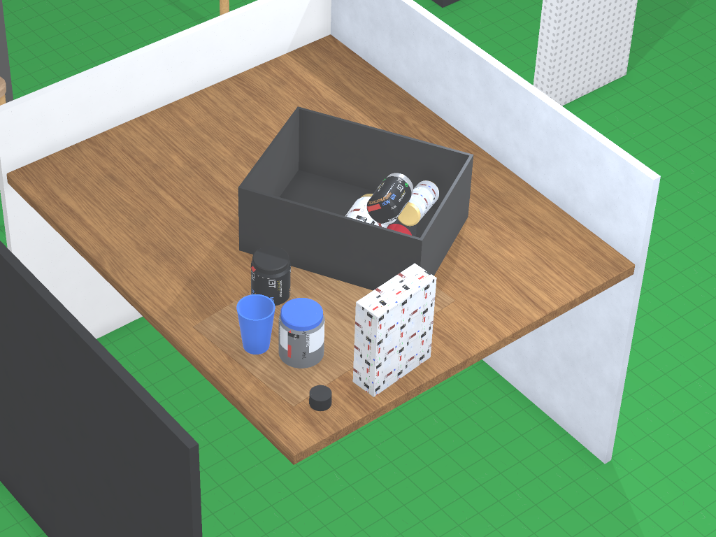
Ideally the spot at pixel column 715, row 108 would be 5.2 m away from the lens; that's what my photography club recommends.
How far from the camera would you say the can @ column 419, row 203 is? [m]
3.89 m.
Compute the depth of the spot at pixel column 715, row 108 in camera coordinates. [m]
5.38 m.
